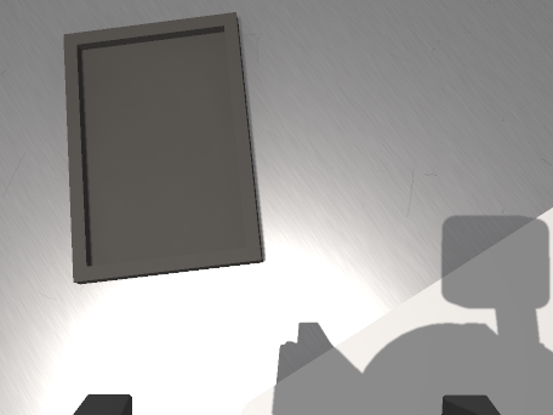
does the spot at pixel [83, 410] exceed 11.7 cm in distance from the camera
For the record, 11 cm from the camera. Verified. no
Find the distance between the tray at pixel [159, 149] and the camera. In camera coordinates, the tray at pixel [159, 149] has a depth of 31.2 cm.
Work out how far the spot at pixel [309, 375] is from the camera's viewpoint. The spot at pixel [309, 375] has a depth from the camera of 28.7 cm.
